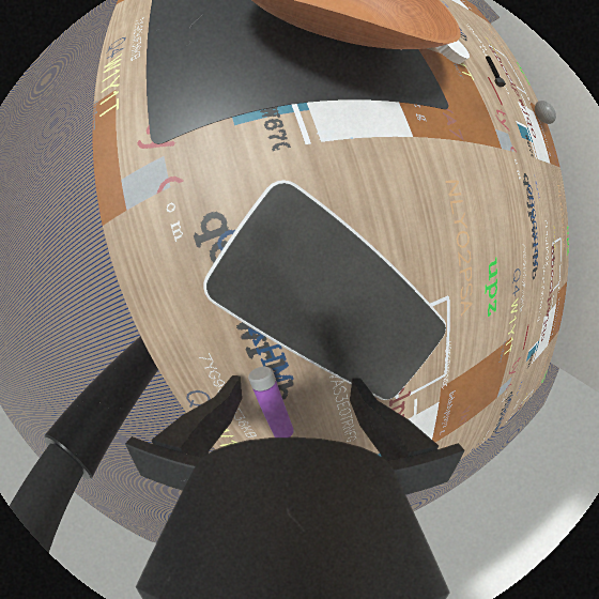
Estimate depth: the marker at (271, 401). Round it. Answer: 0.13 m.
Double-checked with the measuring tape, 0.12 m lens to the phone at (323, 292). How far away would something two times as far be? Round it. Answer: 0.24 m.
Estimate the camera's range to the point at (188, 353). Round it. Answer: 0.13 m.
